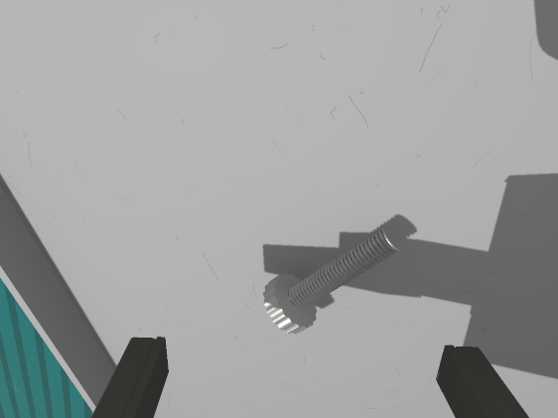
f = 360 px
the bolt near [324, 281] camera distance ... 10.9cm
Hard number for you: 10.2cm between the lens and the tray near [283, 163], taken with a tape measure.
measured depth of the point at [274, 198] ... 10.8cm
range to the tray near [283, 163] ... 10.2cm
